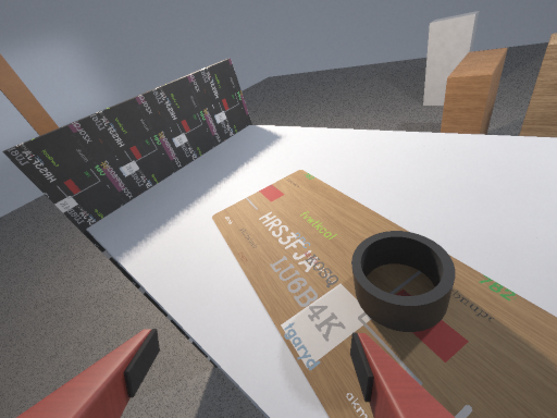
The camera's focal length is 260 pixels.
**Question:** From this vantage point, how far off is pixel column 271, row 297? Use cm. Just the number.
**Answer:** 32.7

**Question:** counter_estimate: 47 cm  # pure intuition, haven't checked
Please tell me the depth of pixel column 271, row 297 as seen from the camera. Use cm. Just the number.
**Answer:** 32.7

